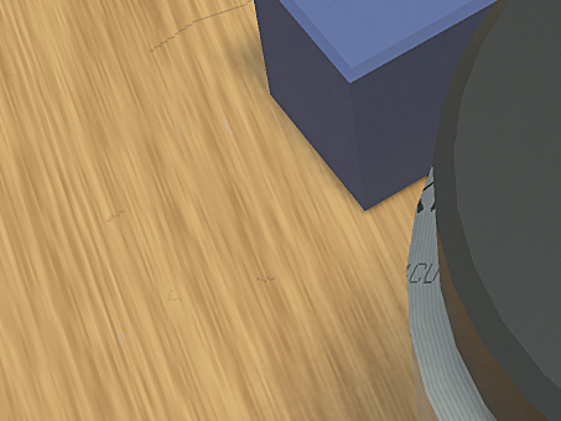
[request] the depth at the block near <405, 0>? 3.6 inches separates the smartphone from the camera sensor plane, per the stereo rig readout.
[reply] Around 11.4 inches.
